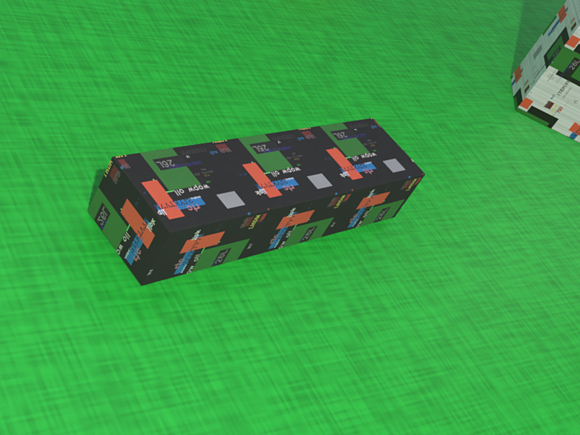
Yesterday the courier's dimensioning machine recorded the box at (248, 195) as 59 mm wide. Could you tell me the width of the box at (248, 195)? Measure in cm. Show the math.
Real size ≈ 5.9 cm (as stated)
No estimate is needed, so the answer is 5.9 cm.
